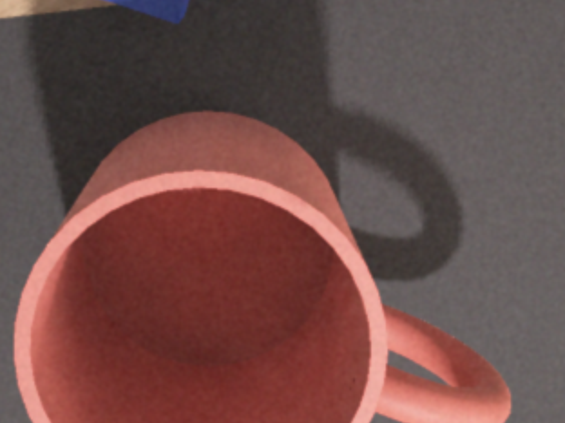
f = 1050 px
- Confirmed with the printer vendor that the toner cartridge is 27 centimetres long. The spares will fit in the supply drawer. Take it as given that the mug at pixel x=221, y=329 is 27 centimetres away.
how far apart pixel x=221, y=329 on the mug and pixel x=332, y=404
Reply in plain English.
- Straight line: 6 centimetres.
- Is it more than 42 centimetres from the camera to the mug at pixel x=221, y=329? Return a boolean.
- false
